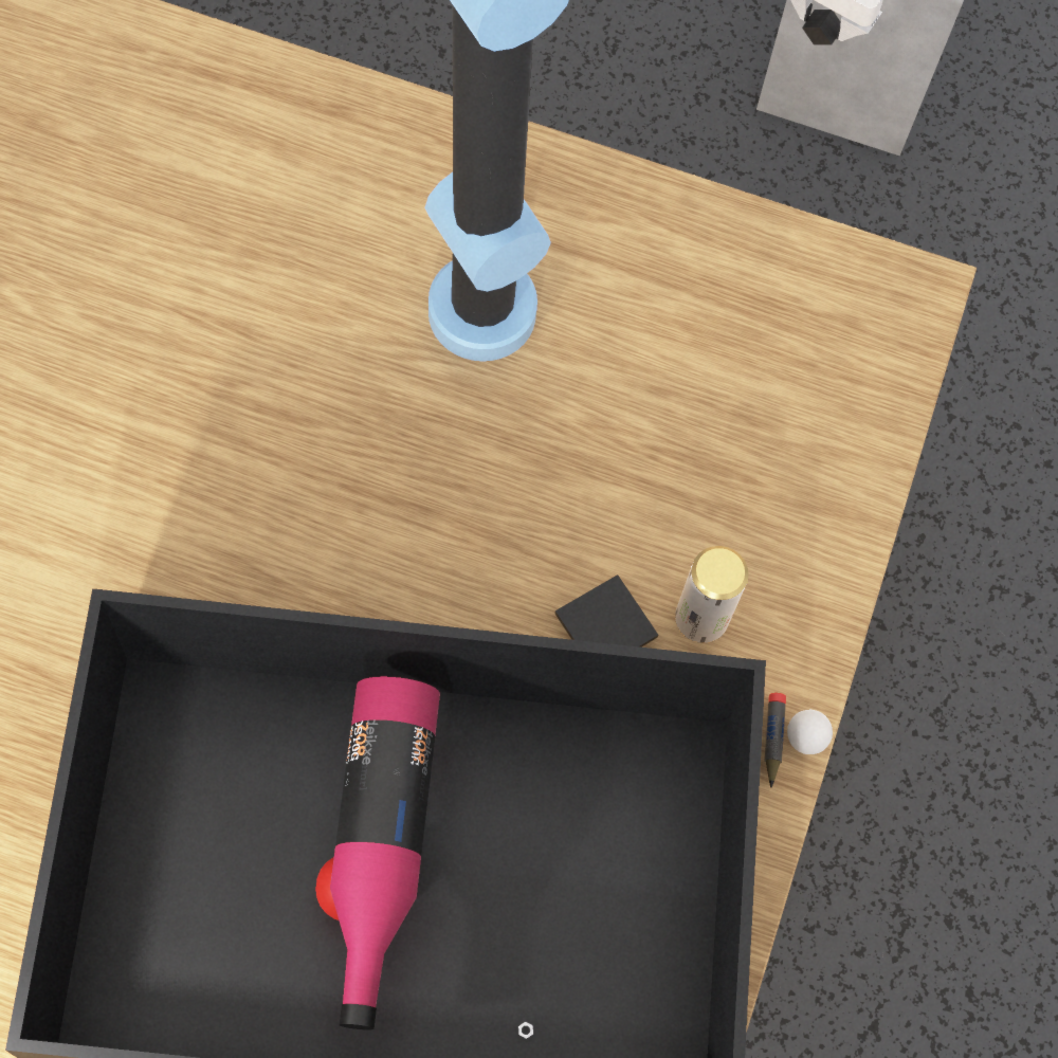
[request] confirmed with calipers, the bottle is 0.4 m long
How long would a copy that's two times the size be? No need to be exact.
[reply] 0.8 m
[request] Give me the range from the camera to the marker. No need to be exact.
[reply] about 2.5 m
